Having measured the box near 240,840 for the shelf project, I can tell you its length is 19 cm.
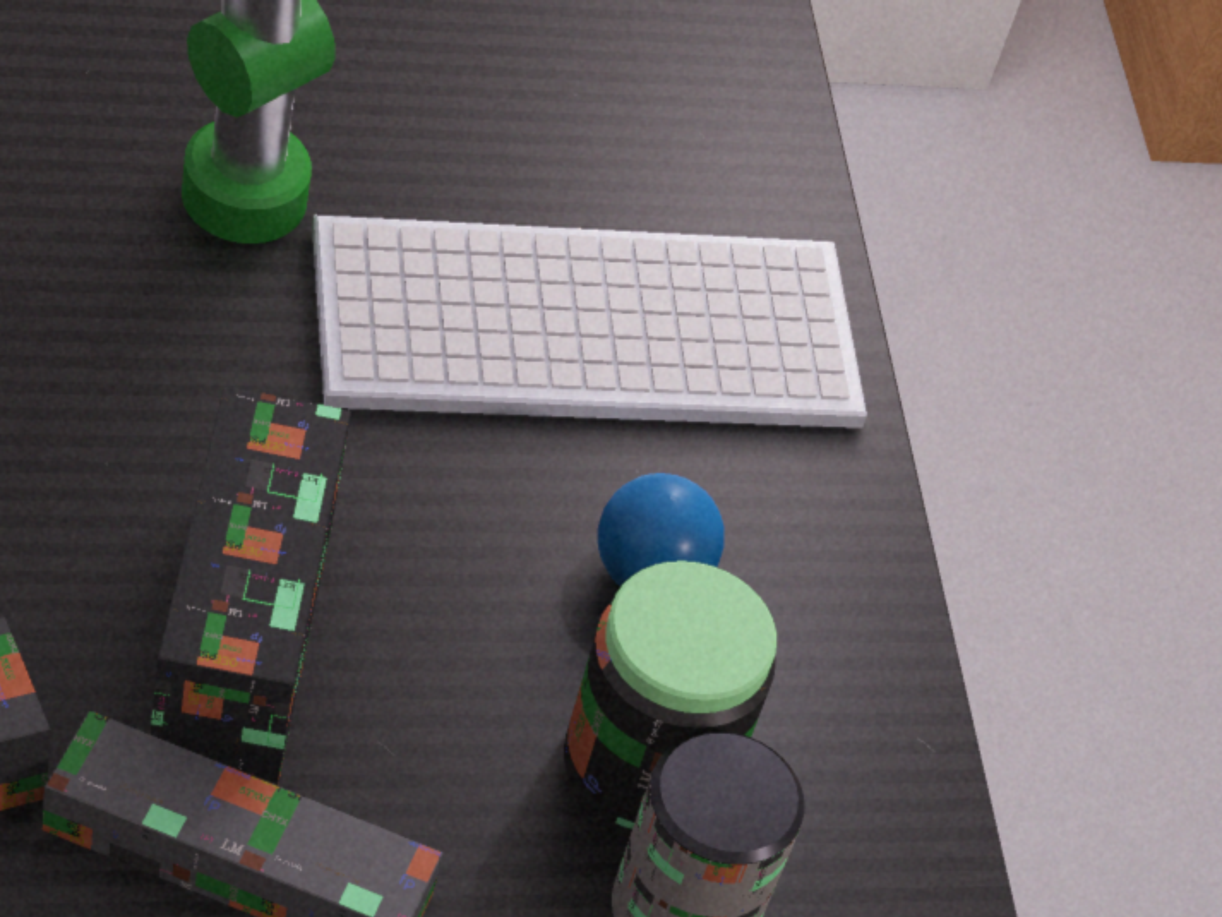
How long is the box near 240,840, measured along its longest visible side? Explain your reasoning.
Actual size = 19.0 cm (your figure)
No estimate is needed, so the answer is 19.0 cm.
